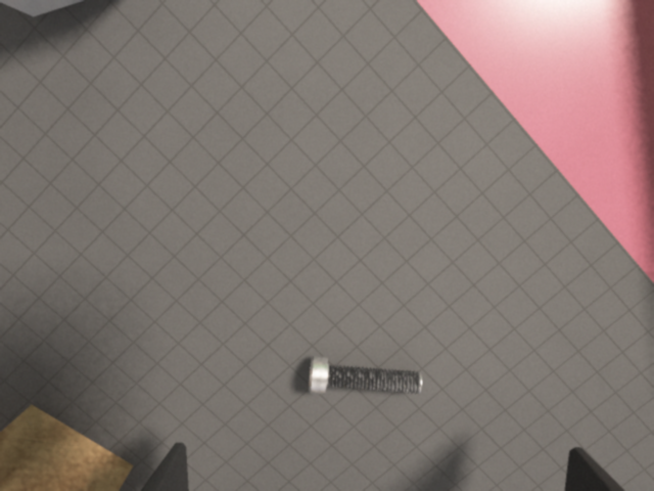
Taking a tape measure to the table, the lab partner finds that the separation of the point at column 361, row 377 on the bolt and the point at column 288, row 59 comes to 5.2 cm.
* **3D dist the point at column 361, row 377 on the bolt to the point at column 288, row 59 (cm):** 5.2
